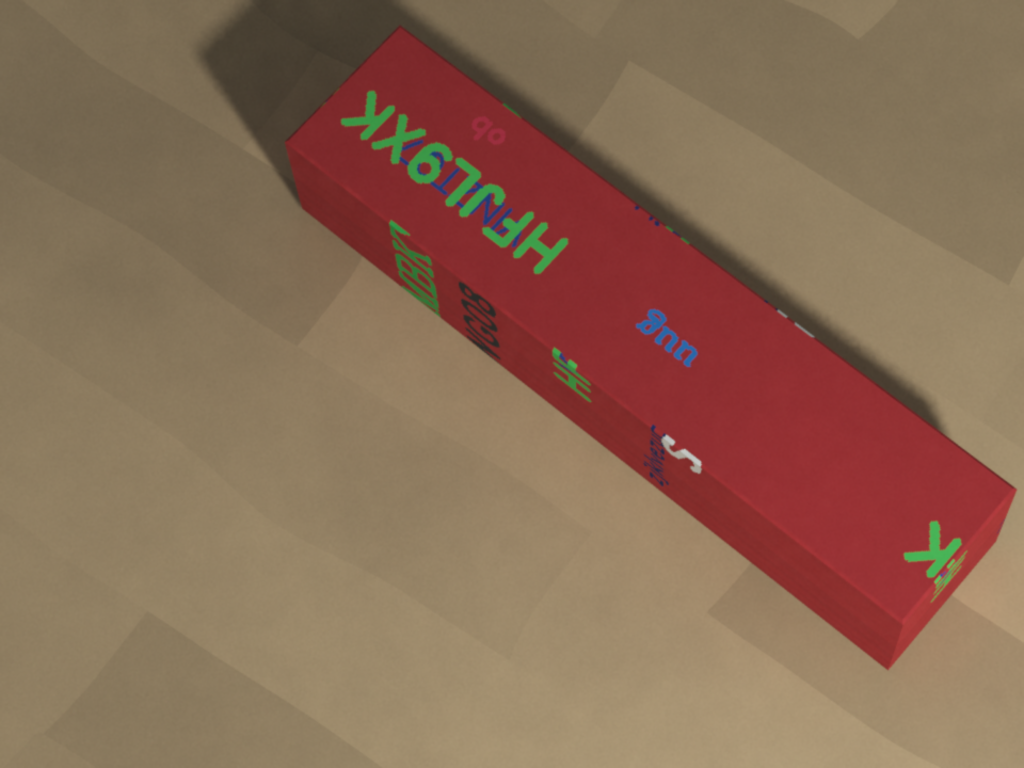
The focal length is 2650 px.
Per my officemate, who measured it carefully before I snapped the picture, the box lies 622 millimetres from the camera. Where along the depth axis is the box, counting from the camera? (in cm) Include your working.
Distance from the camera: about 62.2 cm, as given
Answer: 62.2 cm
